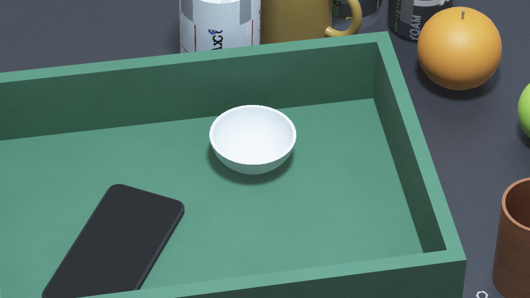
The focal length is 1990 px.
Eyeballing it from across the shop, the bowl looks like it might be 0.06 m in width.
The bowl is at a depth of 1.87 m.
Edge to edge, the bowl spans 0.08 m.
